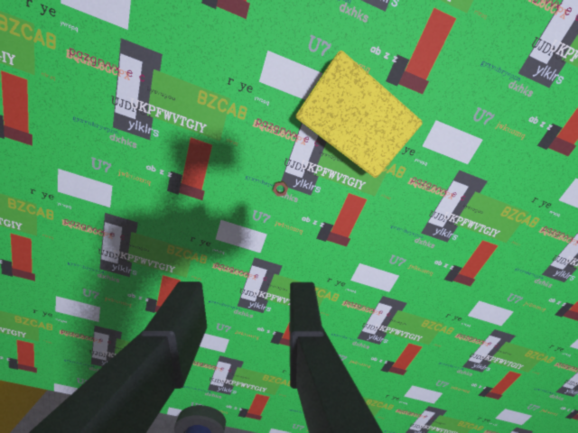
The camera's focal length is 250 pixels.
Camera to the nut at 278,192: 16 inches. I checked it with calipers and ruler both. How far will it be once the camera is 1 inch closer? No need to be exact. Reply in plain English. That would be 15 inches.
